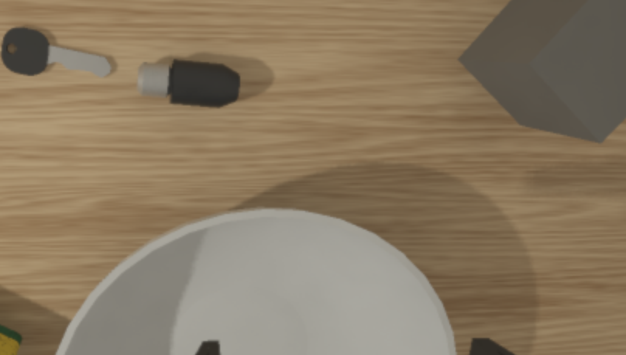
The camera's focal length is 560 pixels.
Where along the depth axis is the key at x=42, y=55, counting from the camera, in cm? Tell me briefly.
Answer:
20.9 centimetres.
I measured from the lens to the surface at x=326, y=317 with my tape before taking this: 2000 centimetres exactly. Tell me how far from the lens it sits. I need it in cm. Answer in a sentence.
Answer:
2000 centimetres can't be right. It looks like about 27.6 centimetres.
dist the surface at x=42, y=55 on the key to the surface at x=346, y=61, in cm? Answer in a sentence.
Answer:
It's about 12.9 centimetres.
